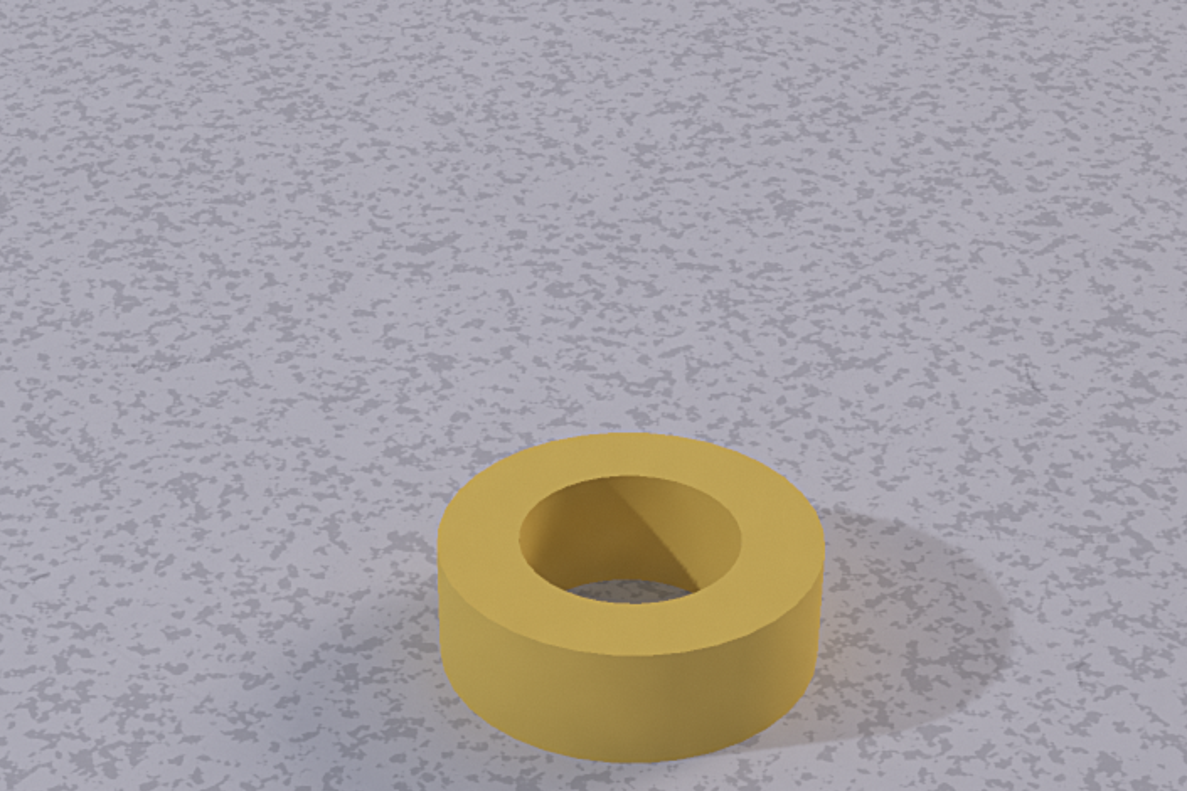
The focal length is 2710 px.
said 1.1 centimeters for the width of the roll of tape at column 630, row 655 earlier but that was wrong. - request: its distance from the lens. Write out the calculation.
Physical size ≈ 5.3 cm
Edge pixels: (438, 598), (820, 598)
Size in pixels = 820 − 438 = 382 px
Distance from the camera = focal length × physical size / size in pixels = 2710 × 5.3 / 382 = 37.6 cm
